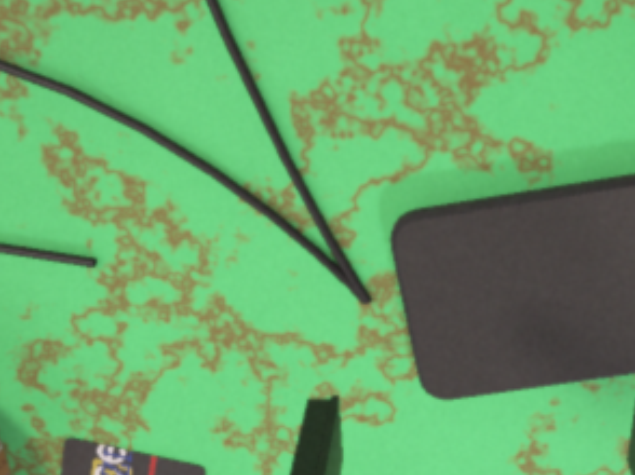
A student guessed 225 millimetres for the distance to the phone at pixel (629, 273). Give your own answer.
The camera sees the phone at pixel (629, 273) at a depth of 239 millimetres.
